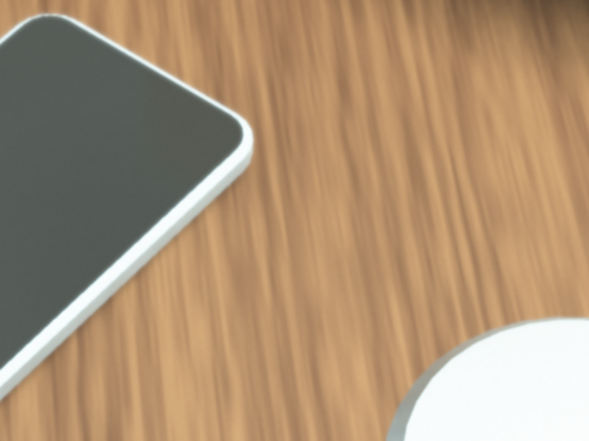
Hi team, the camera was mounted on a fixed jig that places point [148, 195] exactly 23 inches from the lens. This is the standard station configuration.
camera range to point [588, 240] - 23 inches
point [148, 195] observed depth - 23 inches
